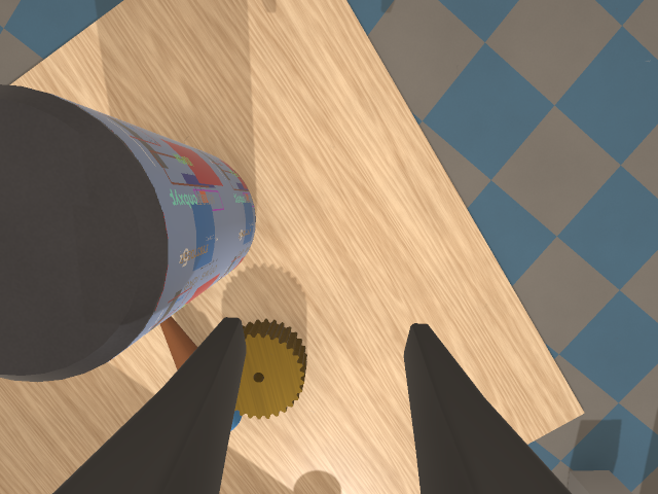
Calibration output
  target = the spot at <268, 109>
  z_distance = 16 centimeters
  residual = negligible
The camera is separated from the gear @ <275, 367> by 16 centimeters.
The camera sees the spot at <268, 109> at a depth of 16 centimeters.
